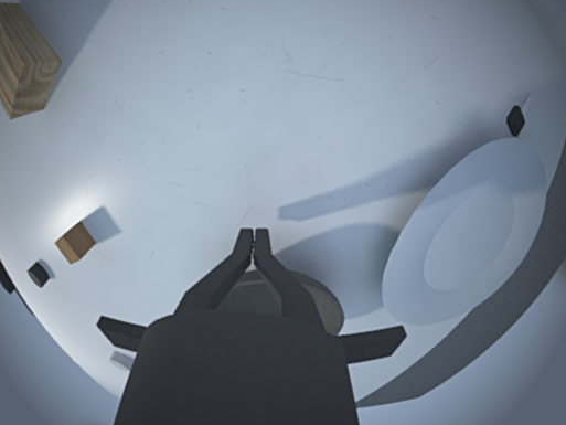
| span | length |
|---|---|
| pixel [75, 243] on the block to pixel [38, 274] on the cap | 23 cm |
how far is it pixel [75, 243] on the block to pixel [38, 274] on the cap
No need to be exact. The answer is 23 cm.
